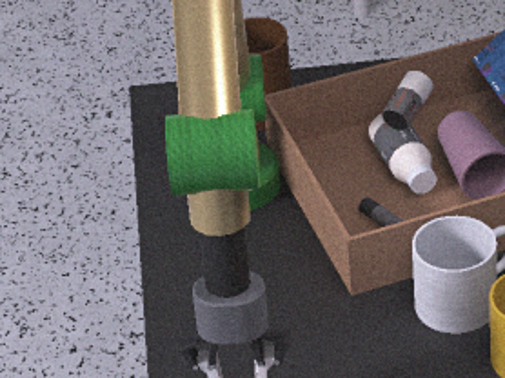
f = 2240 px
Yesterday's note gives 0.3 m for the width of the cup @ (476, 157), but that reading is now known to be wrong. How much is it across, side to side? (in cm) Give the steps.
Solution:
Depth ≈ 237.9 cm
Opposite edges: (450, 164), (498, 143)
Span in pixels = sqrt((498 - 450)^2 + (164 - 143)^2) = 52 px
Physical span = depth * span in pixels / focal length = 237.9 * 52 / 2240 = 5.5 cm
